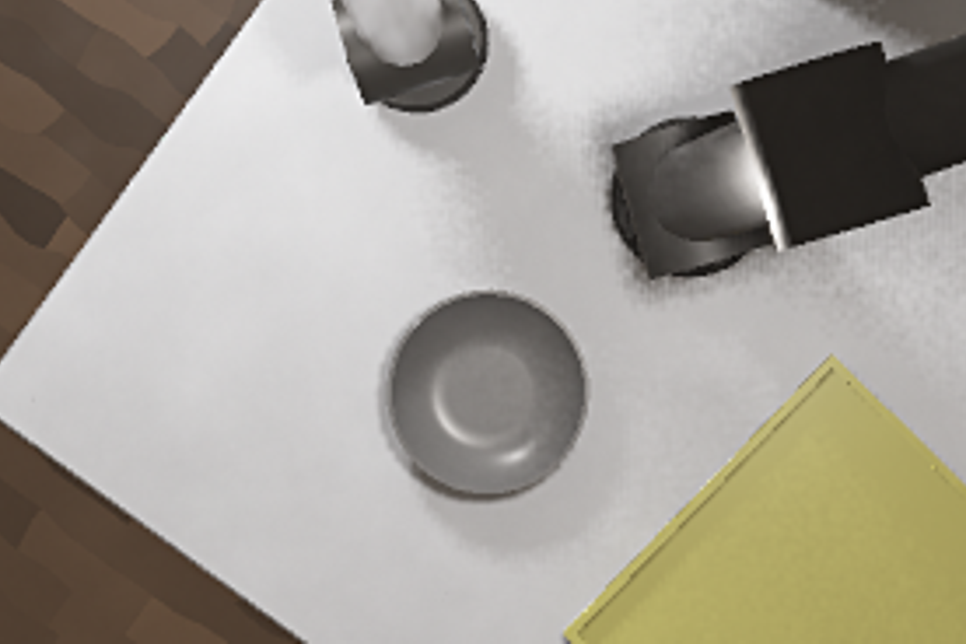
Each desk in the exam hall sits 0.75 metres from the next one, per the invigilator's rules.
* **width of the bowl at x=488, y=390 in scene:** 0.12 metres
